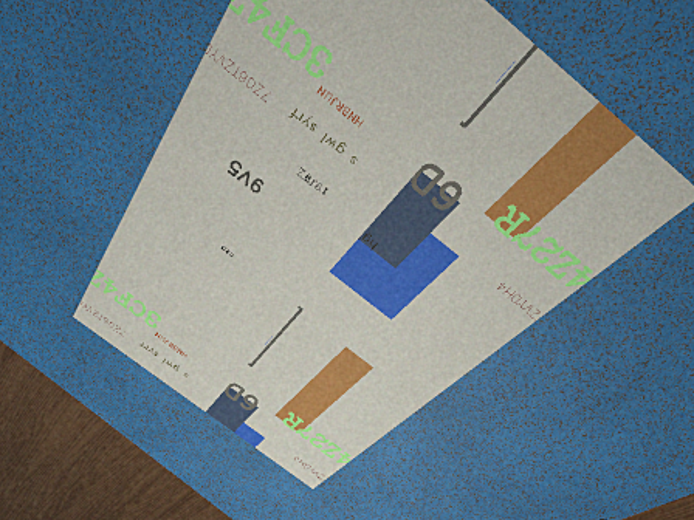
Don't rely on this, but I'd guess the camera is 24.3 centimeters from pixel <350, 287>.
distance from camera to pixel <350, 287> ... 27.2 centimeters.
